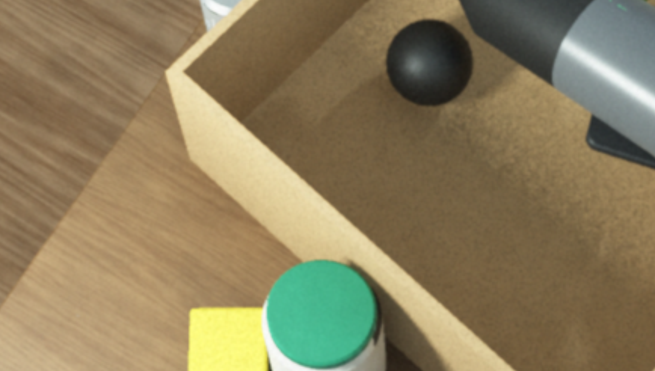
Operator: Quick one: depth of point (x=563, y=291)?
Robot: ~5.7 ft
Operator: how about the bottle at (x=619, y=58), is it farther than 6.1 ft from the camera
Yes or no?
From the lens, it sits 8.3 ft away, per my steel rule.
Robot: Yes
